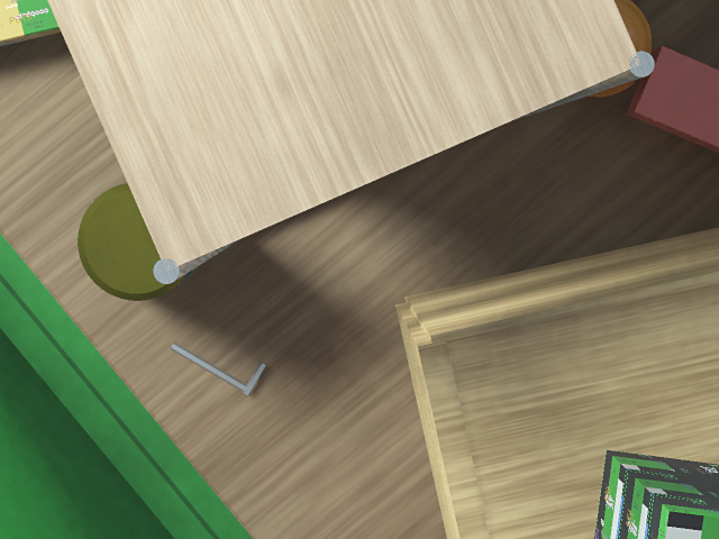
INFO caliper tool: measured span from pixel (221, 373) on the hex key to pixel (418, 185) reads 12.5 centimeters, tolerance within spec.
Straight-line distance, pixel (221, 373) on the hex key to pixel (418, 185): 12.5 centimeters.
